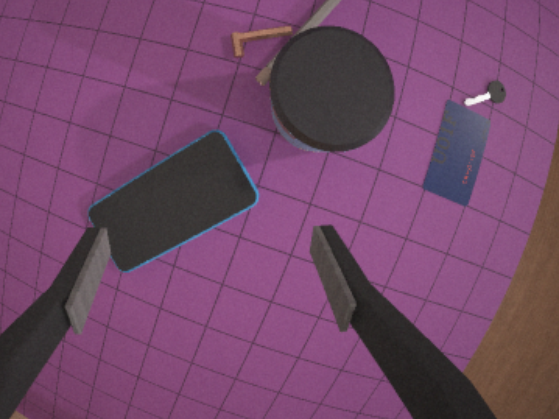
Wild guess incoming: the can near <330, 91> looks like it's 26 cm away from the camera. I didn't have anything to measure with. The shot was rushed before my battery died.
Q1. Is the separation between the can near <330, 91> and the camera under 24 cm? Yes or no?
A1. Yes.

